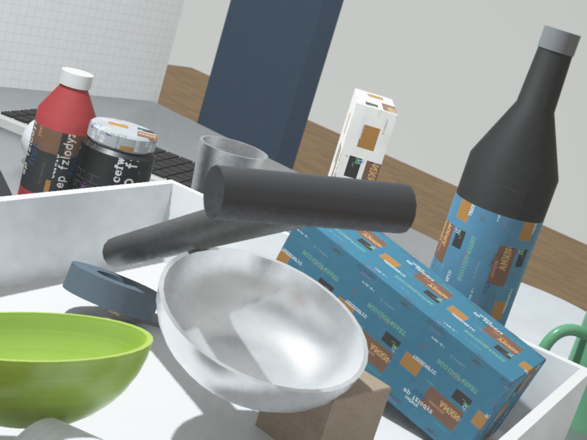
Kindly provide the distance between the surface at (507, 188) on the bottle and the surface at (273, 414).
~28.3 cm
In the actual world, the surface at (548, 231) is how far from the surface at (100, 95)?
Approximately 406.1 cm.
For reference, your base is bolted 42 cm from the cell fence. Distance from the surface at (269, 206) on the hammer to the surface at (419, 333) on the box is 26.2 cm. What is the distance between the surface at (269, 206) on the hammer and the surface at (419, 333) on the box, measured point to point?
26.2 cm
